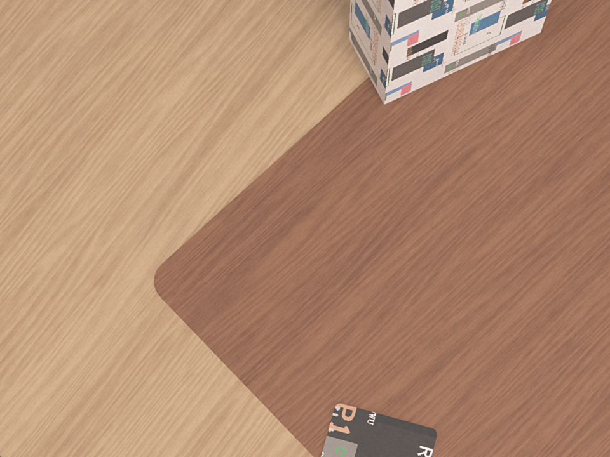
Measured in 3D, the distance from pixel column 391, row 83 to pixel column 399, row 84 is 0.9 cm.
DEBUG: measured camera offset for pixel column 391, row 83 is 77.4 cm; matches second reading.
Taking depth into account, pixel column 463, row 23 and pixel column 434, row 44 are 1.9 cm apart.
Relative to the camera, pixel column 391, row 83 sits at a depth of 77.4 cm.
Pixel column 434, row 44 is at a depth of 75 cm.
